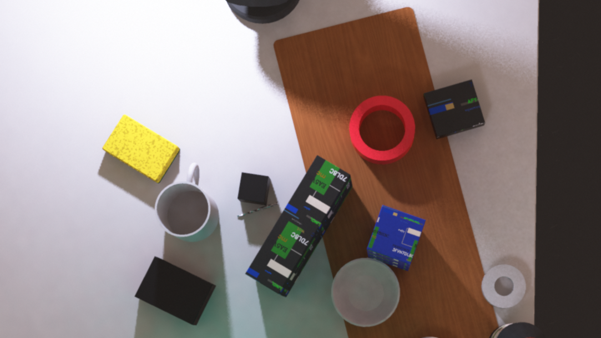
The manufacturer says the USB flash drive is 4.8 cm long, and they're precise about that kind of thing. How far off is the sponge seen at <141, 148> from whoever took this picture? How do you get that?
True size ≈ 11.1 cm
Opposite edges: (112, 131), (170, 166)
Size in the image = √((170 − 112)² + (166 − 131)²) = 68 px
Focal length ≈ 1310 px
Distance = focal length × true size / size in the image = 1310 × 11.1 / 68 = 213.8 cm
